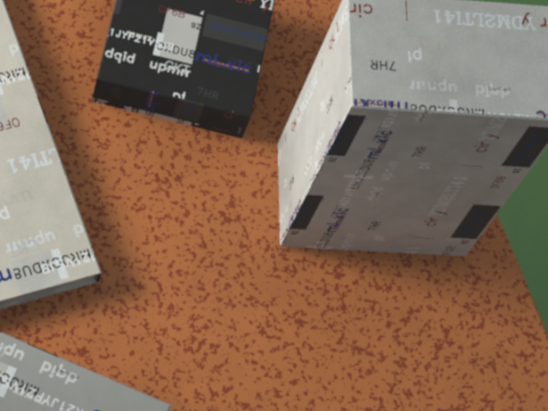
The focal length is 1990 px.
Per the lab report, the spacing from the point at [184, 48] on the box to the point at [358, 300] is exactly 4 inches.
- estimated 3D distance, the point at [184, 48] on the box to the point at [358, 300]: 4 inches
